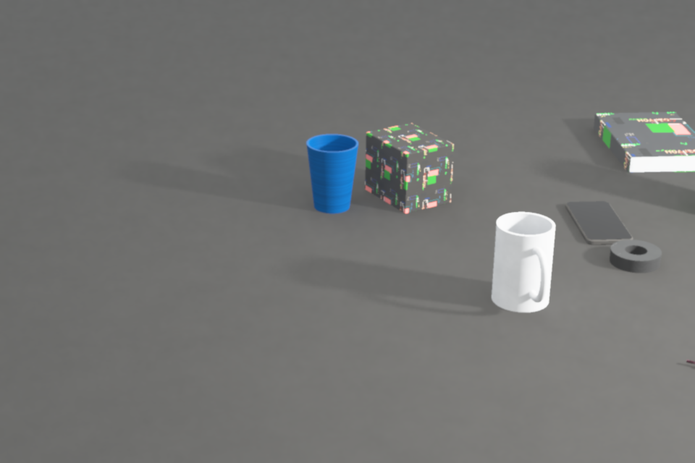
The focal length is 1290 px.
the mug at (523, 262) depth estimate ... 5.5 ft.
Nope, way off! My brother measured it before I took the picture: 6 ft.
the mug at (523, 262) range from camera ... 6 ft.
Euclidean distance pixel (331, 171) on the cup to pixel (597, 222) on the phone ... 1.5 ft.
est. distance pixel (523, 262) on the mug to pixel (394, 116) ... 2.8 ft.
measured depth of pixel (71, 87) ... 9.1 ft.
